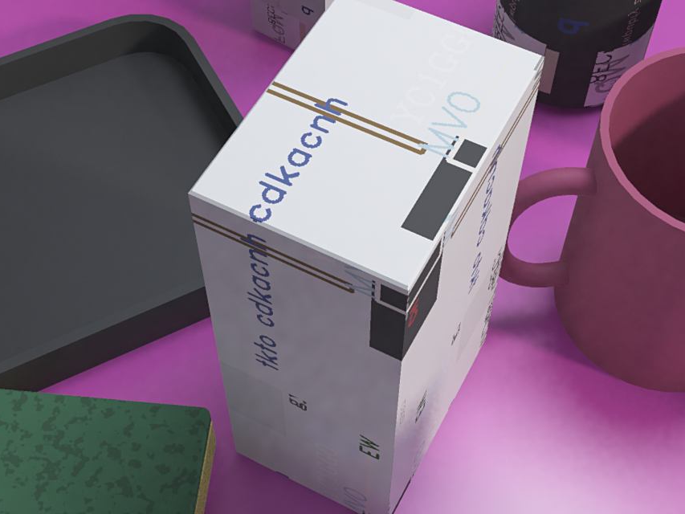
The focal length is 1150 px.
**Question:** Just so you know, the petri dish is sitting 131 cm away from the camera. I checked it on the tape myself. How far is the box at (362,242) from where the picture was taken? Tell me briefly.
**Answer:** About 29.3 cm from the camera.

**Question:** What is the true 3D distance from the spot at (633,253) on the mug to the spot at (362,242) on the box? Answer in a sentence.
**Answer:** That's roughly 14.2 cm.

